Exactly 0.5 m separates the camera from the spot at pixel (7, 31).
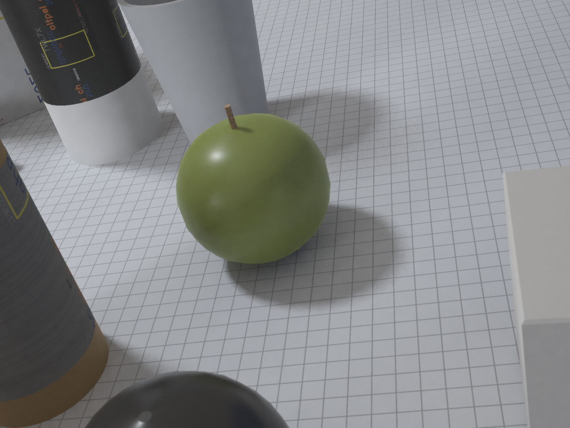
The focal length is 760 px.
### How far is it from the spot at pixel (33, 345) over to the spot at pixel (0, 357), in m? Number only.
0.012

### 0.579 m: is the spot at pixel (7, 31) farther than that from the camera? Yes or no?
no

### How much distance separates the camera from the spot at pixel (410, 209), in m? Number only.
0.34

